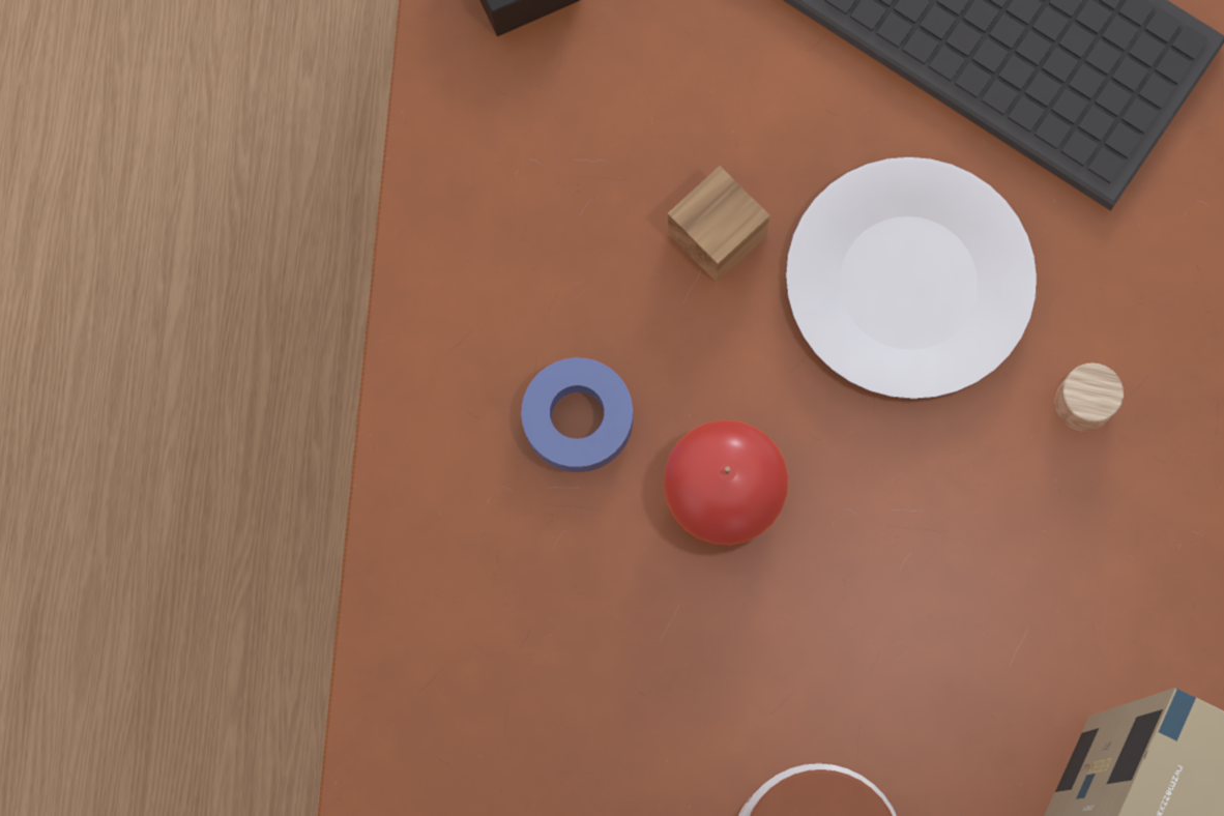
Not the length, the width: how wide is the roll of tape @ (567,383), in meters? 0.06 metres, roughly.
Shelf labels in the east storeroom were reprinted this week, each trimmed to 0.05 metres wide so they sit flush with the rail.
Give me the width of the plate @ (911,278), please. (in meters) 0.15 metres, roughly.
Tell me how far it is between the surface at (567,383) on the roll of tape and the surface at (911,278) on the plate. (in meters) Straight line: 0.22 metres.
